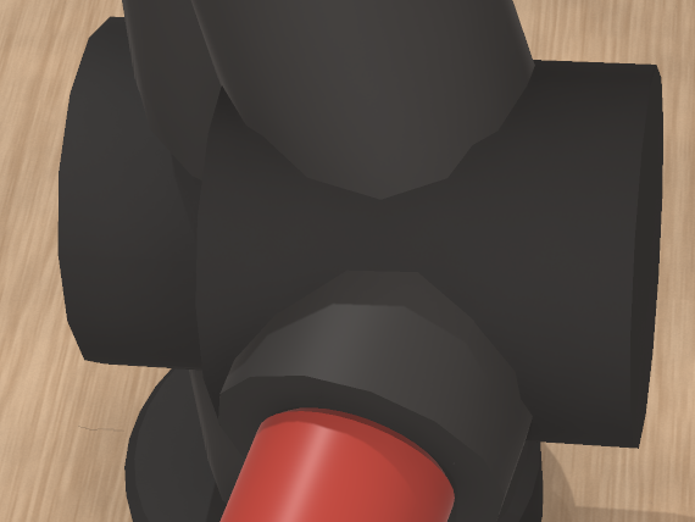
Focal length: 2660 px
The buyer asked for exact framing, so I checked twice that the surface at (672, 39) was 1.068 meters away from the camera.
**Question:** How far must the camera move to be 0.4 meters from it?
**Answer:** 0.668 meters.

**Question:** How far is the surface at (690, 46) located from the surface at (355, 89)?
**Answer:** Approximately 0.398 meters.

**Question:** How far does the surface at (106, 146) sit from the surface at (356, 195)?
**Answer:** Approximately 0.097 meters.

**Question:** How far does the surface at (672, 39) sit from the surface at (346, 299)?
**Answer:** Approximately 0.404 meters.

